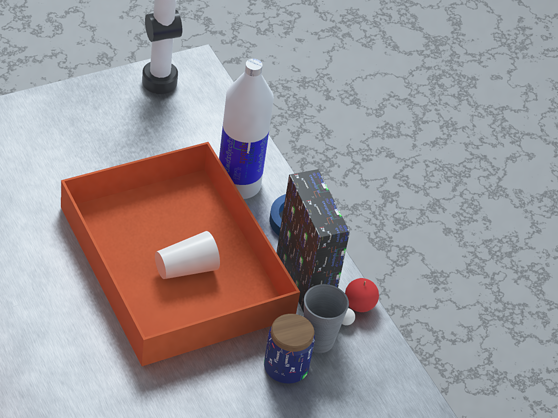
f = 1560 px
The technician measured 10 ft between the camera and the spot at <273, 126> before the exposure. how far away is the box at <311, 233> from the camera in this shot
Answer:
7 ft.
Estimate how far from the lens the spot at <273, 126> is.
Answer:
10 ft.
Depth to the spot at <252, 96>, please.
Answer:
7 ft.
